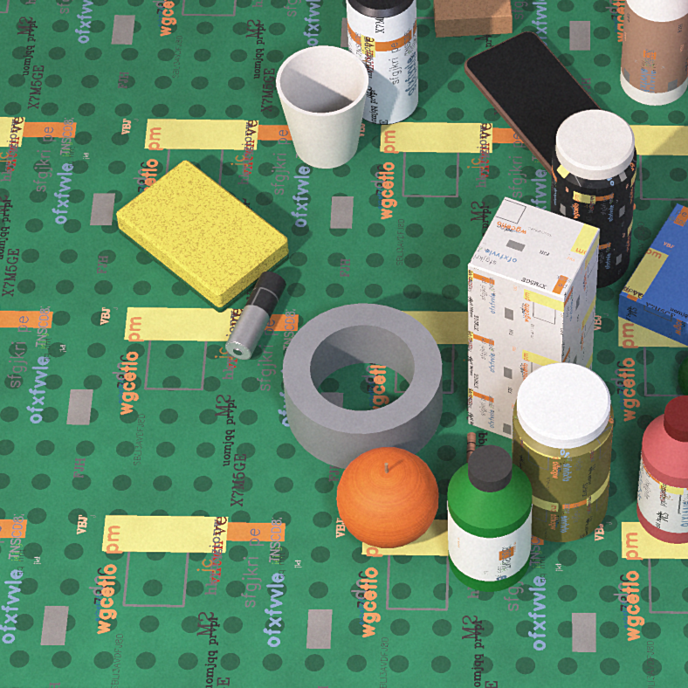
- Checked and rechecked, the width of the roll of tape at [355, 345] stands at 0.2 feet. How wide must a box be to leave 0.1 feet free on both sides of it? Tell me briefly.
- It works out to 0.4 feet.
